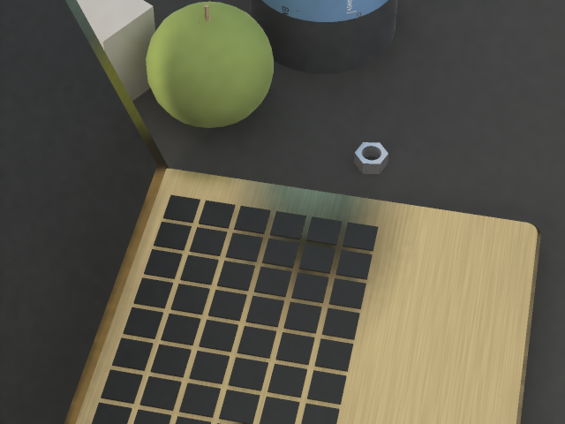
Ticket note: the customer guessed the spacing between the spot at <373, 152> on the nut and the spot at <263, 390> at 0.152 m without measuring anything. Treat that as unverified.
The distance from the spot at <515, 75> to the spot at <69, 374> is 0.33 m.
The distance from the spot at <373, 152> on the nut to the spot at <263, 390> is 0.174 m.
